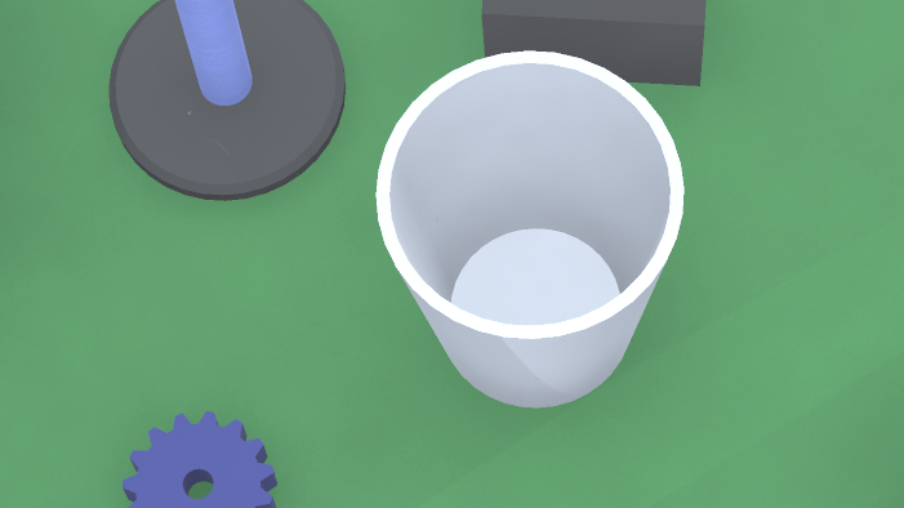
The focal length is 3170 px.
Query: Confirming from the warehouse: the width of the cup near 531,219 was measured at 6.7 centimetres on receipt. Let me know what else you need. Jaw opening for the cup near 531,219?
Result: 6.7 centimetres
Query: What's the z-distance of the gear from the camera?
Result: 74.7 centimetres
